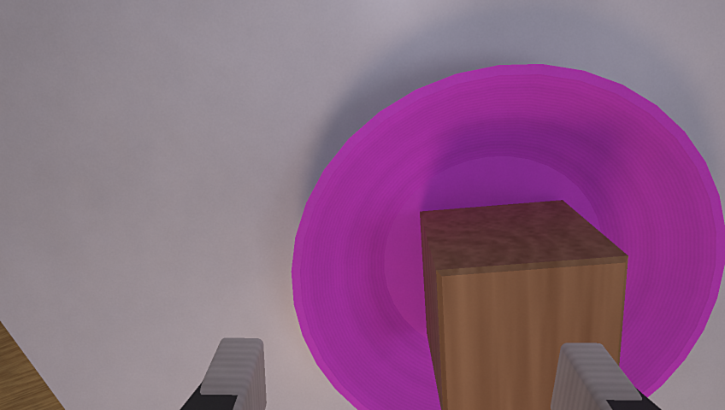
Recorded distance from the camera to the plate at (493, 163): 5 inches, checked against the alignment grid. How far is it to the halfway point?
Going by the figure you gave, it's 2.5 inches.
